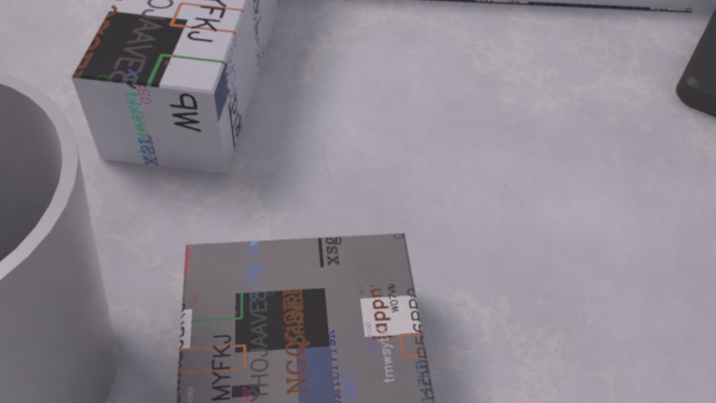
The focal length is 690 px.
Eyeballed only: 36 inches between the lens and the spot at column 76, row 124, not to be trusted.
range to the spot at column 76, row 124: 10 inches
